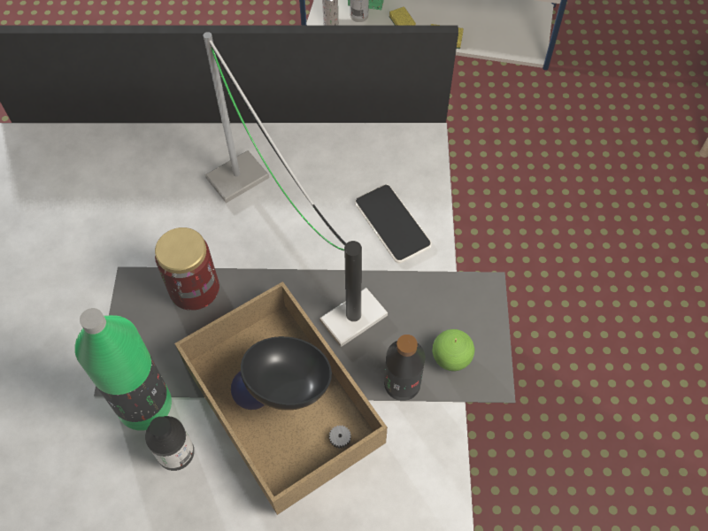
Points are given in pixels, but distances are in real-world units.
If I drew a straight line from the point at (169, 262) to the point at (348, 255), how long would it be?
A string stretched from the point at (169, 262) to the point at (348, 255) would measure 0.3 metres.
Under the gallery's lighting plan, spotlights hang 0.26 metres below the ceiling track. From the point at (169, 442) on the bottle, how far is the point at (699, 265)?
Taking depth into account, the point at (169, 442) on the bottle and the point at (699, 265) are 1.77 metres apart.
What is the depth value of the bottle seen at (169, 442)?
The bottle seen at (169, 442) has a depth from the camera of 1.22 metres.
